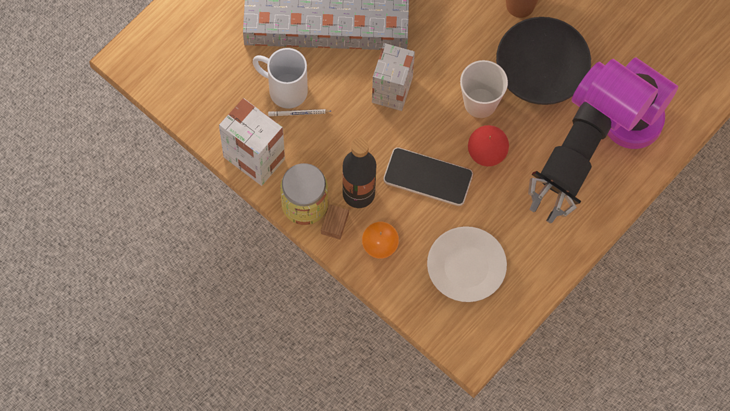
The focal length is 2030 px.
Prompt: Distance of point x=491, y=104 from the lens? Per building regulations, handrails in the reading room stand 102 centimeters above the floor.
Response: 370 centimeters

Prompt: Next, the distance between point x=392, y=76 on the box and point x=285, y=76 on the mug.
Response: 23 centimeters

